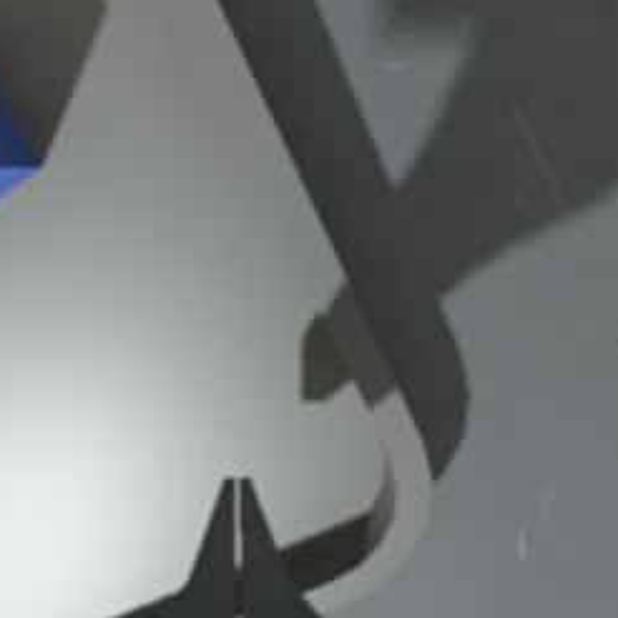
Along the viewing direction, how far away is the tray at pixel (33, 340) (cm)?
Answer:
12.9
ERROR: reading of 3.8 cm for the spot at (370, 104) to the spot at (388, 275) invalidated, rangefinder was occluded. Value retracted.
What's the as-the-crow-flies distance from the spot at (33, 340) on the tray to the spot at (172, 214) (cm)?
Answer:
4.5
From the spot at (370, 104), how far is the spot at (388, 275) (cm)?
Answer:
3.6
